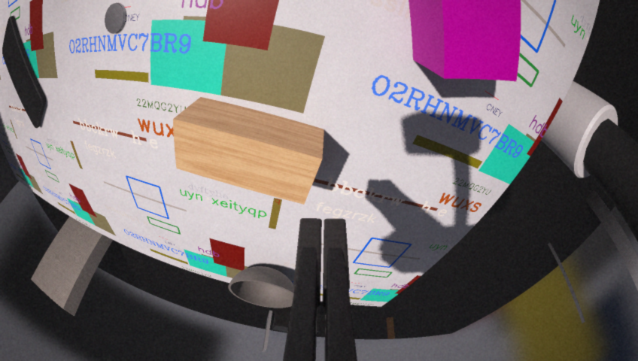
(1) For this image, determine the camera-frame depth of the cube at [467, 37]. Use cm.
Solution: 7
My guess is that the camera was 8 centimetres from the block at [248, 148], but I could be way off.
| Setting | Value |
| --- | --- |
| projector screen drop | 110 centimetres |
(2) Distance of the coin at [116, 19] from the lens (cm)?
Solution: 9
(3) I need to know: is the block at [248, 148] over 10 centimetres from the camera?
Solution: Yep.
